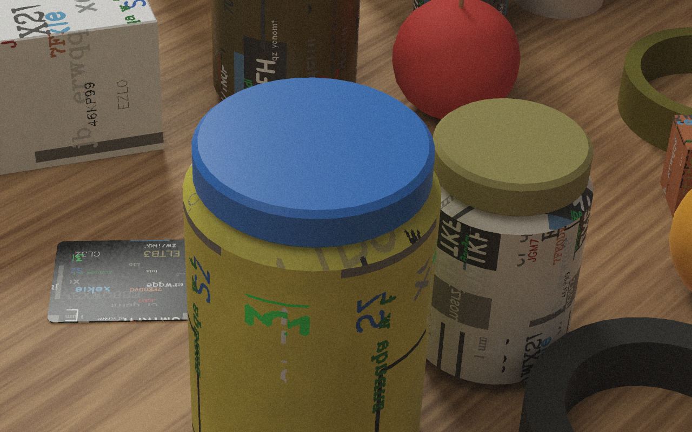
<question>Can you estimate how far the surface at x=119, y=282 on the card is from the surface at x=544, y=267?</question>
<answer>The distance is about 19.2 cm.</answer>
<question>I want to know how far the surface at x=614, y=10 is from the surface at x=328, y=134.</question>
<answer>About 40 cm, straight-line.</answer>
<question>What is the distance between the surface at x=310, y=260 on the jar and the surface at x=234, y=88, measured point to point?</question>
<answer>About 28.2 cm.</answer>
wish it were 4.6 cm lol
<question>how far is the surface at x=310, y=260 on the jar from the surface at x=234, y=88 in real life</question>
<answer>About 28.2 cm apart.</answer>
